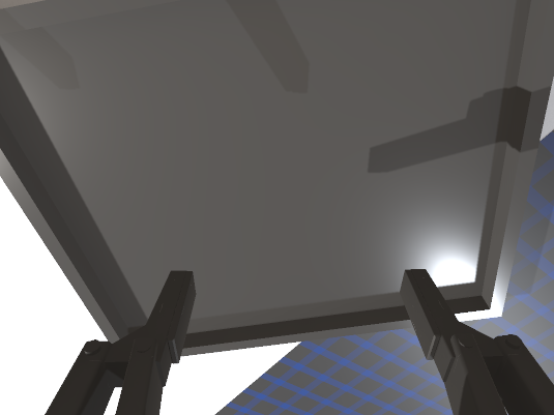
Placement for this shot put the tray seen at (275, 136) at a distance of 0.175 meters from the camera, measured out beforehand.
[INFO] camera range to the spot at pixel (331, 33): 0.151 meters
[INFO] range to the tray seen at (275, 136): 0.175 meters
